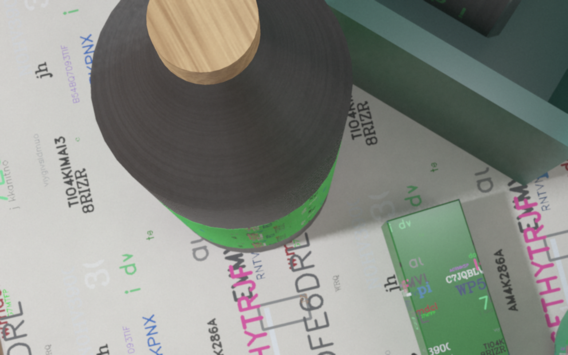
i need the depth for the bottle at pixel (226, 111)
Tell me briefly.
It's roughly 338 mm from the lens.
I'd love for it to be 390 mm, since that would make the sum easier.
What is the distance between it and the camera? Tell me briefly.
That's 338 mm.
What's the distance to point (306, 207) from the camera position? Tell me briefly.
Roughly 481 mm.
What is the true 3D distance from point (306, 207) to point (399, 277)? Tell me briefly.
approx 130 mm
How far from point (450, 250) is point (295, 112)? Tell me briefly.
roughly 237 mm
